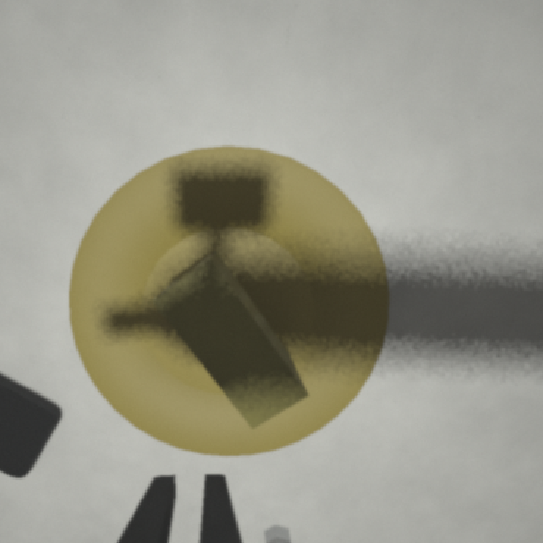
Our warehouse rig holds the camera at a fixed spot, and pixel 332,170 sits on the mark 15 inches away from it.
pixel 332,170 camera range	15 inches.
